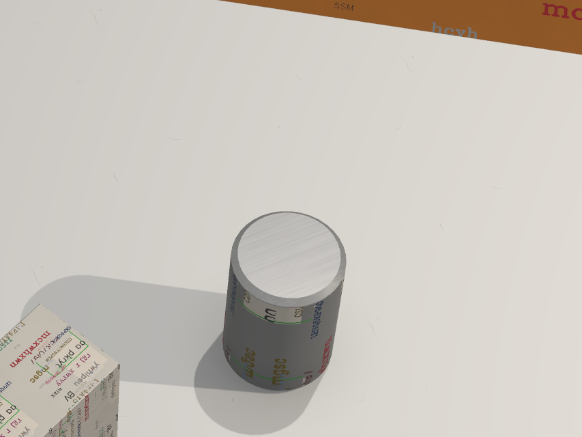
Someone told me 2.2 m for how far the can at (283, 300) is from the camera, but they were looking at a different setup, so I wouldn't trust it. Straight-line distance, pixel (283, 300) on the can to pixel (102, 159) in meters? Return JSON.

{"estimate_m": 0.24}

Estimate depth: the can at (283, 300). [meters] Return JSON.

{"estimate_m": 1.63}

